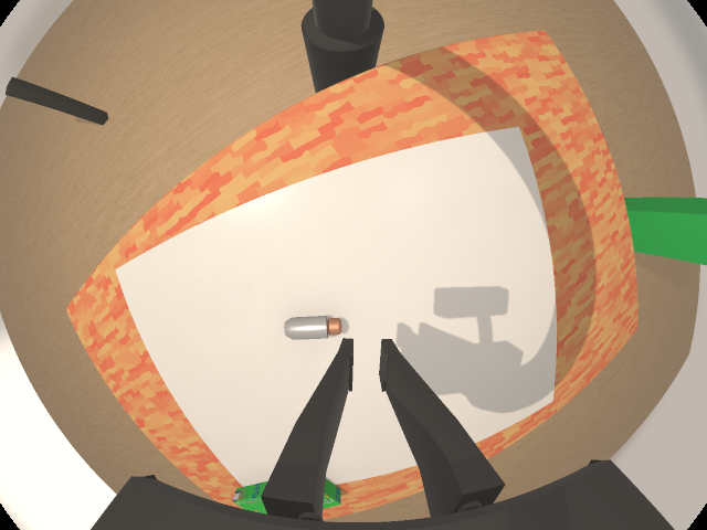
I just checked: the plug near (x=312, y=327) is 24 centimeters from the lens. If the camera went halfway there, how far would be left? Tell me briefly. That comes to 12 centimeters.
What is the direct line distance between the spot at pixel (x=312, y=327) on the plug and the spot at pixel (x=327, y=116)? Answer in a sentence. From the spot at pixel (x=312, y=327) on the plug to the spot at pixel (x=327, y=116) it is 20.4 centimeters.
